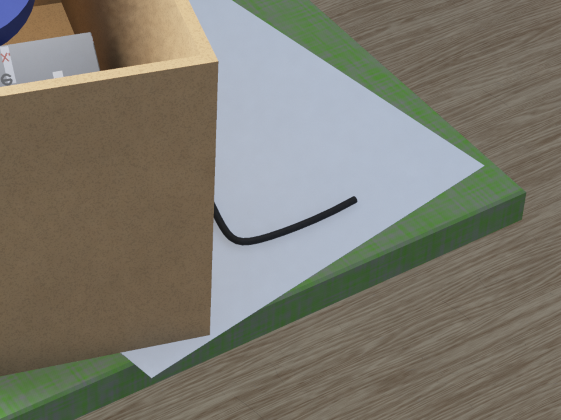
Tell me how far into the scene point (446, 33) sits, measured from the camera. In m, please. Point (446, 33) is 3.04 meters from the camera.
3.04 meters.
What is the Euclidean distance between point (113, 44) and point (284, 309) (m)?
Roughly 0.22 meters.
